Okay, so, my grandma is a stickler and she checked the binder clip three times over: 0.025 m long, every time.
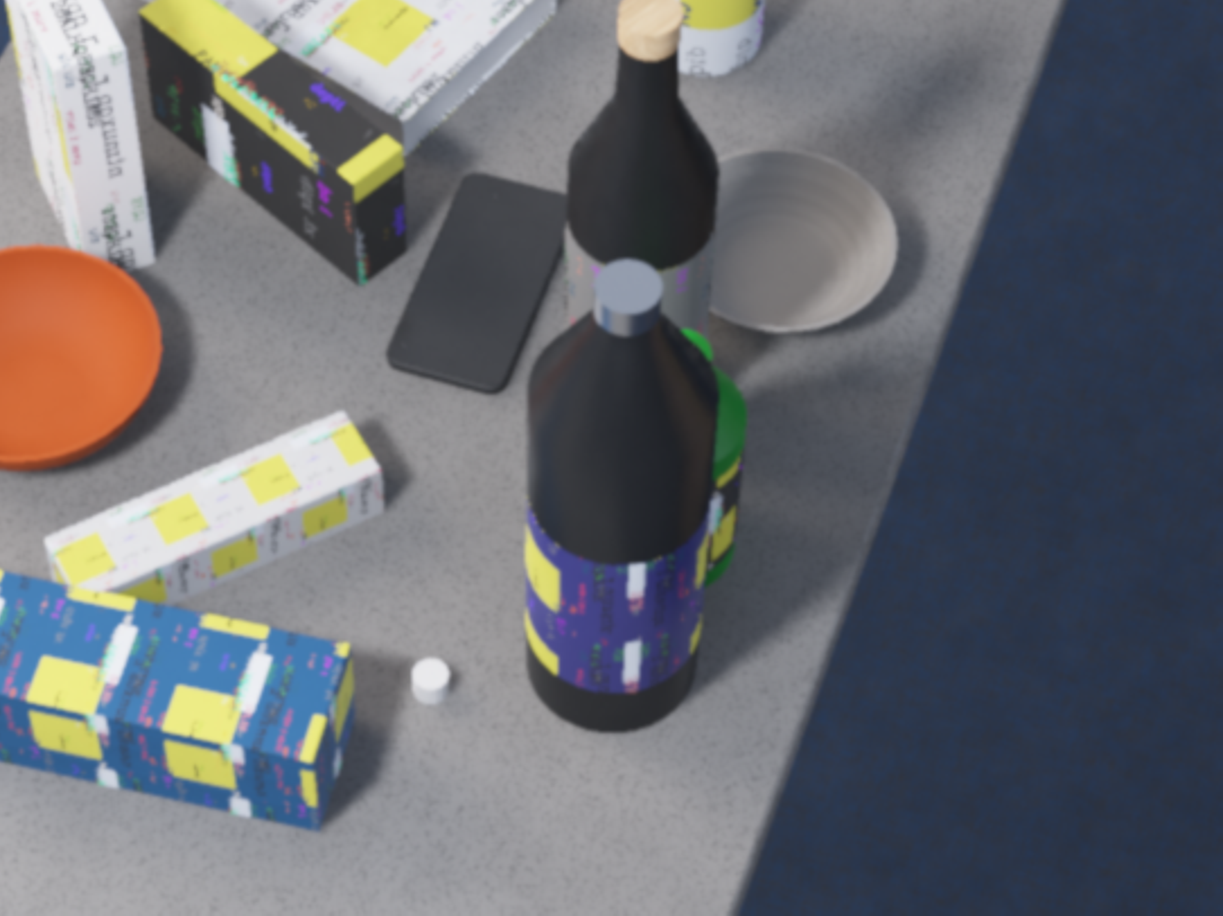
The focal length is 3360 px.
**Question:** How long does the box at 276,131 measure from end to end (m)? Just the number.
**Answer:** 0.19

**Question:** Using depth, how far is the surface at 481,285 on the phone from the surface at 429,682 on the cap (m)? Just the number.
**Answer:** 0.26

